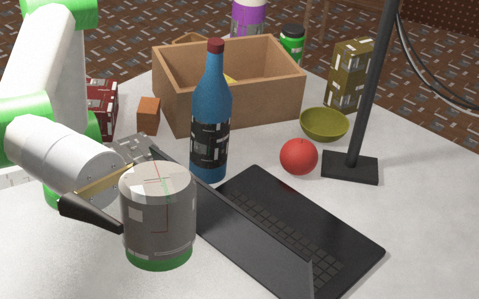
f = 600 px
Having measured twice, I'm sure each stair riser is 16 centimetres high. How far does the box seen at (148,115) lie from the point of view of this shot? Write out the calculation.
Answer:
Physical span ≈ 8.2 cm
Endpoints: (146, 134), (150, 97)
Apparent span = √((150 - 146)² + (134 - 97)²) = 37 px
Depth = focal length · physical span / apparent span = 600 · 8.2 / 37 = 133.0 cm
